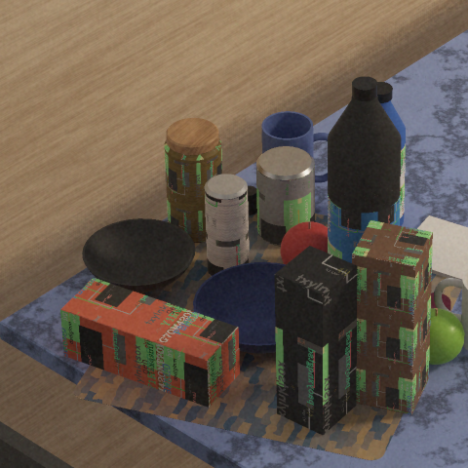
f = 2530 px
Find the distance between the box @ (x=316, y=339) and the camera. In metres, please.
2.85
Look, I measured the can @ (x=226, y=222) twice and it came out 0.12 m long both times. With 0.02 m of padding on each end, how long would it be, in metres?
0.16
